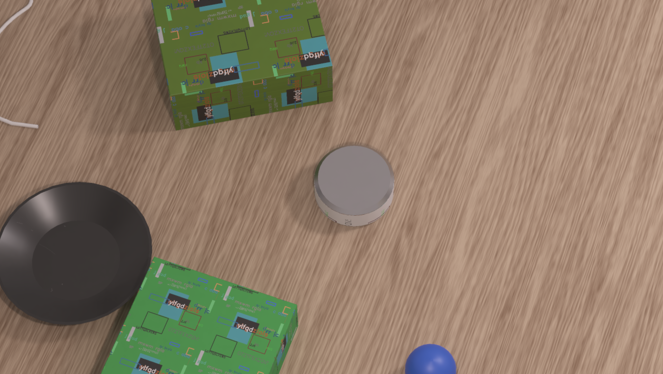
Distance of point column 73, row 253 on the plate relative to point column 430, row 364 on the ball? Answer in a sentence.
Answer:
A string stretched from point column 430, row 364 on the ball to point column 73, row 253 on the plate would measure 0.4 metres.
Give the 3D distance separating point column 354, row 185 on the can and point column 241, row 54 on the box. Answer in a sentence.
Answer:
As the crow flies, point column 354, row 185 on the can to point column 241, row 54 on the box is 0.19 metres.
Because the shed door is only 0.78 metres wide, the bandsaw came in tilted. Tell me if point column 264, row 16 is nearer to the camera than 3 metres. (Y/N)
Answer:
Y
